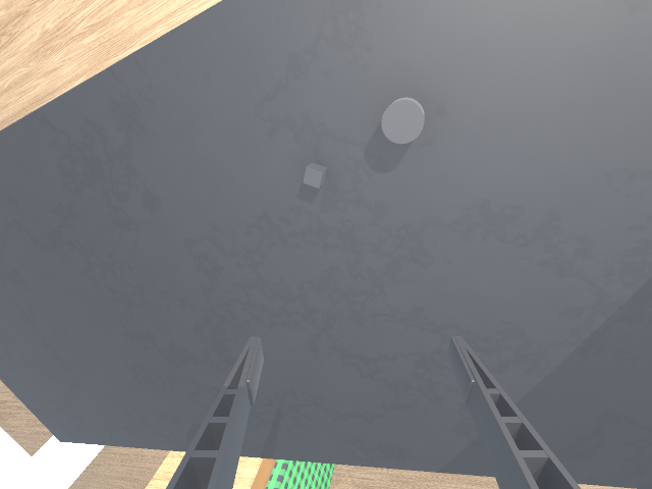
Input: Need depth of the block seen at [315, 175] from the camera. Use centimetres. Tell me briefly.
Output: Maybe 35.9 cm.
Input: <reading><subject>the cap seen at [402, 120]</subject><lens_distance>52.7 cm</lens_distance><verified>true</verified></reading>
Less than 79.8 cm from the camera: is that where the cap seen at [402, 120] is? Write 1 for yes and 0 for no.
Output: 1
